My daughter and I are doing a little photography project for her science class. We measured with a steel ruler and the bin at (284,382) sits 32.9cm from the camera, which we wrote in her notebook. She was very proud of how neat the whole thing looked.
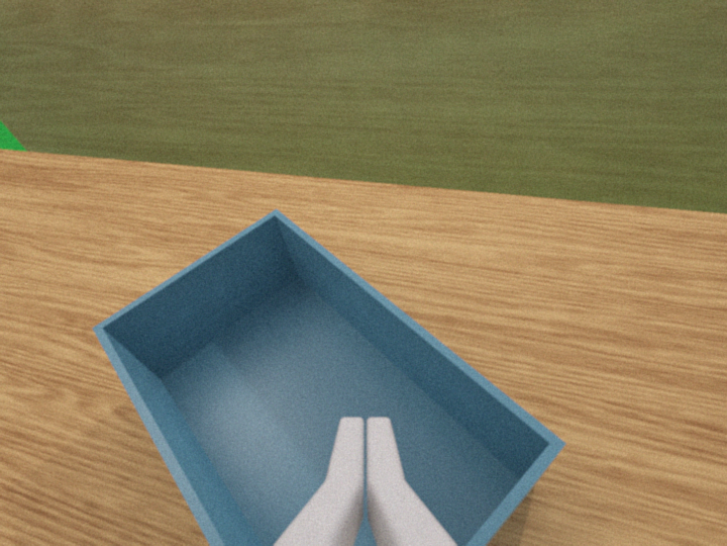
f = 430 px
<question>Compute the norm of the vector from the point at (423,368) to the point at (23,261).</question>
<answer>It comes to 45cm.</answer>
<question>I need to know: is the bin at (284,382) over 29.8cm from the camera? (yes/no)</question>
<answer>yes</answer>
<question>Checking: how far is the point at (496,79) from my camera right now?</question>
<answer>70.8cm.</answer>
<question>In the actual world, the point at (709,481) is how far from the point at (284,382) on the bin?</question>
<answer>28.1cm</answer>
